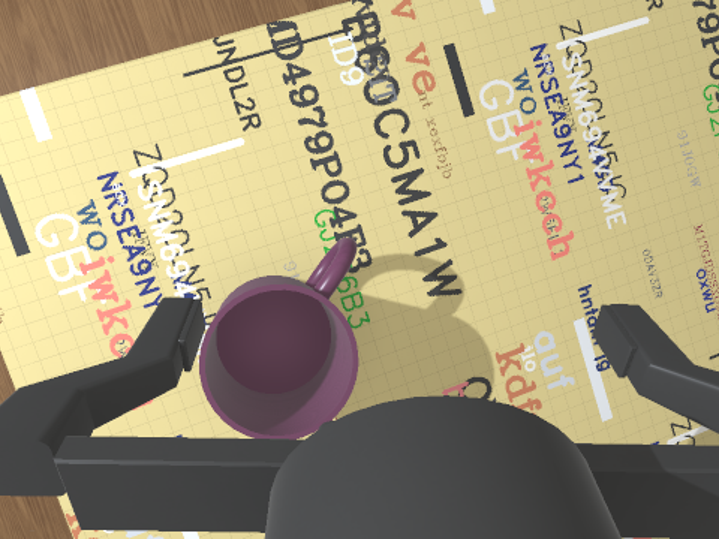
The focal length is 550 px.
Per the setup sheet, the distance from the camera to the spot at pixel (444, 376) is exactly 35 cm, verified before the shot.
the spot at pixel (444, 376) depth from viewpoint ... 35 cm
